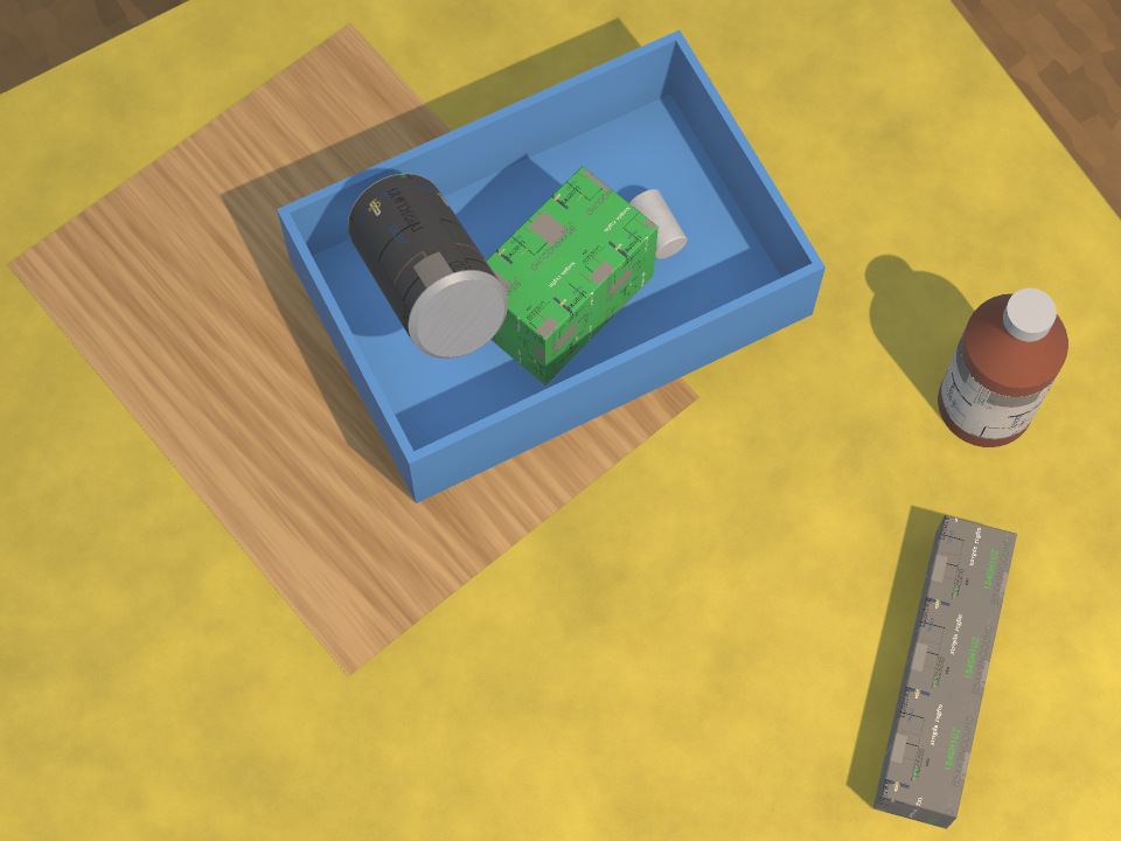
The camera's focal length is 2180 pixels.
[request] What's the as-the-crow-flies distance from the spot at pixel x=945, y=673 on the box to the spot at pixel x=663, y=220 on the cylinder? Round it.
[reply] roughly 0.4 m
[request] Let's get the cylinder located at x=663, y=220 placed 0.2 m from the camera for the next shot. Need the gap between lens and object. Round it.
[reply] roughly 1.5 m
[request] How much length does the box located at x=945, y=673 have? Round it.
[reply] roughly 0.2 m
